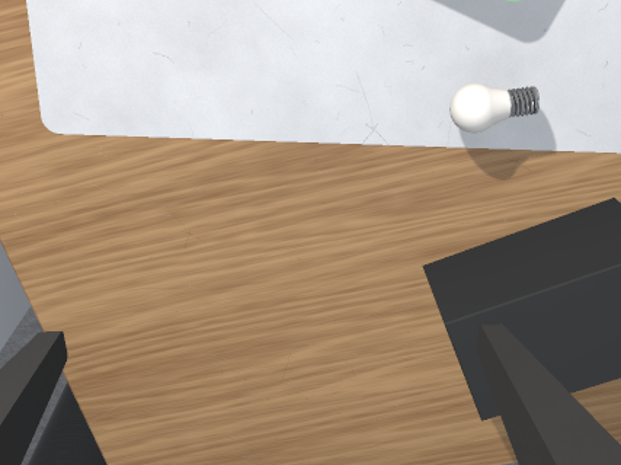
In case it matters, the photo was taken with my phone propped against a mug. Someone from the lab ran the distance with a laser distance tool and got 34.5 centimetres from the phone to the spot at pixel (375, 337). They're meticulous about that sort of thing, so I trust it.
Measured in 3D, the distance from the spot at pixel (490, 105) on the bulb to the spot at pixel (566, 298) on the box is 8.6 centimetres.
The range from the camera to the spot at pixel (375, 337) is 34.5 centimetres.
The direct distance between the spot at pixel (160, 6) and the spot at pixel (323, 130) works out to 8.7 centimetres.
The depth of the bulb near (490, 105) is 27.2 centimetres.
